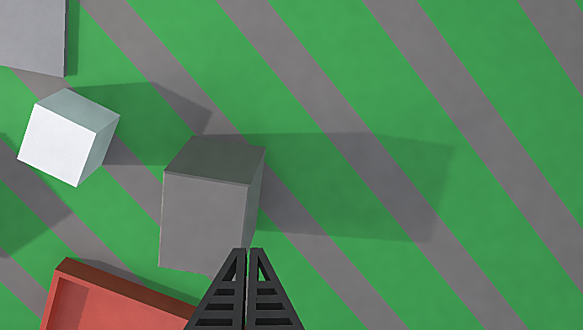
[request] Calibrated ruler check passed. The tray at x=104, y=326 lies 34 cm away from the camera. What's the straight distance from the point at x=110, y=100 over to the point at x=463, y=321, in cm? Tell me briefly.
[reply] Straight line: 22.3 cm.
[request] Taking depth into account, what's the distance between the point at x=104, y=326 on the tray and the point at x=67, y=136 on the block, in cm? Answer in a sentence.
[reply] I get 13.1 cm.
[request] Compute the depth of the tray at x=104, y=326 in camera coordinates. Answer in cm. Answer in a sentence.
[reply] The camera is 34 cm from the tray at x=104, y=326.
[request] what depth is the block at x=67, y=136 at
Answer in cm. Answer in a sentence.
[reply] That's 26.8 cm.
